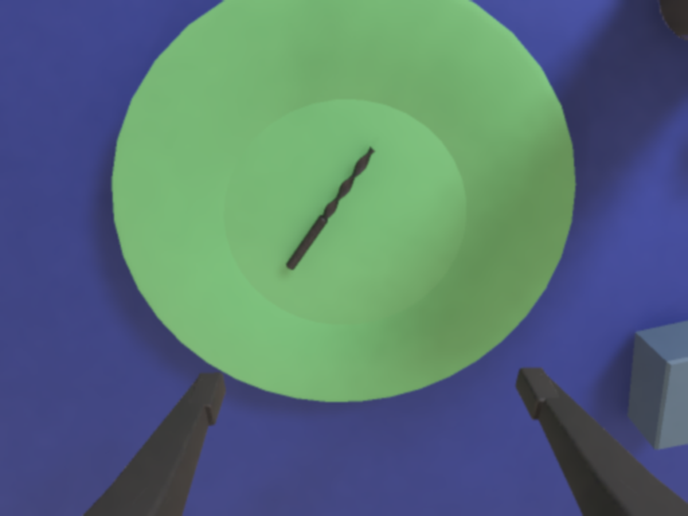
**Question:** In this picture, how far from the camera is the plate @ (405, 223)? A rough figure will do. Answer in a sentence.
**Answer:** The plate @ (405, 223) has a depth from the camera of 0.21 m.

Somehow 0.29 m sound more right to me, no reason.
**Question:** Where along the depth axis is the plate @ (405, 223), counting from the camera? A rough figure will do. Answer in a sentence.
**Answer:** The plate @ (405, 223) is at a depth of 0.21 m.

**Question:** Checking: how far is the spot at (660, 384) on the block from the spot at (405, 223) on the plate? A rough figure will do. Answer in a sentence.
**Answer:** Going straight from the spot at (660, 384) on the block to the spot at (405, 223) on the plate covers 0.18 m.

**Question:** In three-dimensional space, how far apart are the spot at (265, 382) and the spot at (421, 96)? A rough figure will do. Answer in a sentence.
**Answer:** Measured point to point, the spot at (265, 382) and the spot at (421, 96) are 0.17 m apart.

